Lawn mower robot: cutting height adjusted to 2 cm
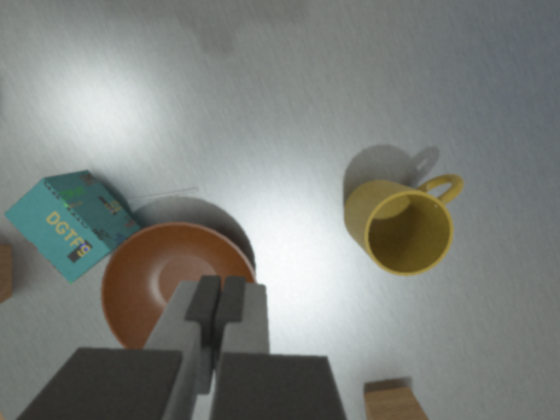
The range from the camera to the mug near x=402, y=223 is 42.4 cm.
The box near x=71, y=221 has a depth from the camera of 32.2 cm.
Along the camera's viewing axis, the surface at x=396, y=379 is 46.6 cm out.
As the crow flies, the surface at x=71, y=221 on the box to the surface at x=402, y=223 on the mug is 33.8 cm.
